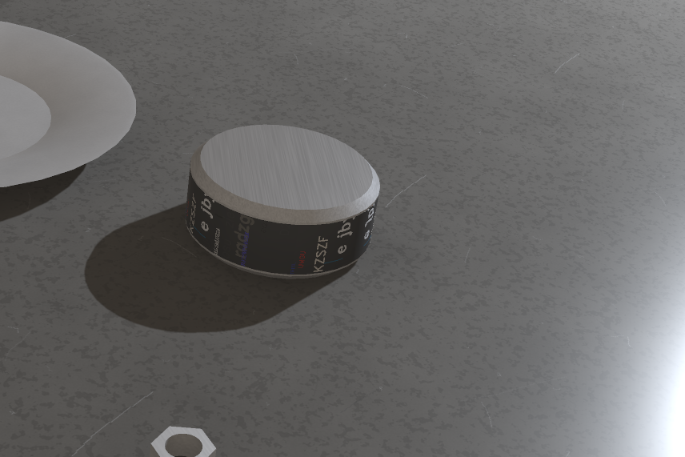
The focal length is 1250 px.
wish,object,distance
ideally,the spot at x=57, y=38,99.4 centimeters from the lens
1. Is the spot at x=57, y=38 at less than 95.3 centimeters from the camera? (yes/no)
Yes
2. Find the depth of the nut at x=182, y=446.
43.5 centimeters
